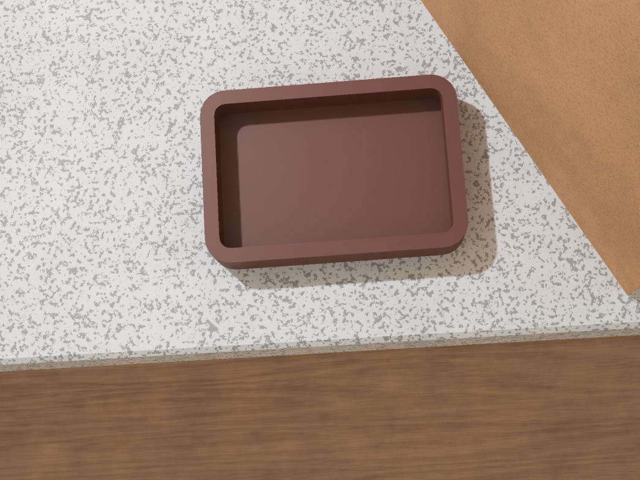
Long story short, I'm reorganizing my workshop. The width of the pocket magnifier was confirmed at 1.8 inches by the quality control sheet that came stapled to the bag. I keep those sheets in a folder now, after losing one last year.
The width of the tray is 2.6 inches.
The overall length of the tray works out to 3.7 inches.
